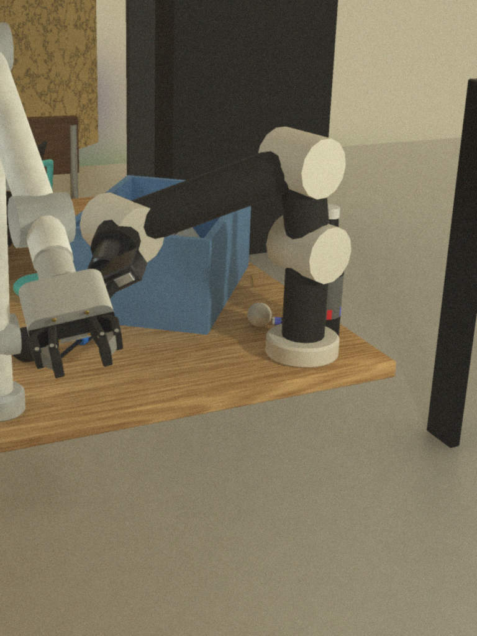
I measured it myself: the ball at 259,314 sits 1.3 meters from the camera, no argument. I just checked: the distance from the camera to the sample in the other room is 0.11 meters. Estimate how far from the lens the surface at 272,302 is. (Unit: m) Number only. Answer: 1.4
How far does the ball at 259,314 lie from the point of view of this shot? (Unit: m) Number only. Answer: 1.3
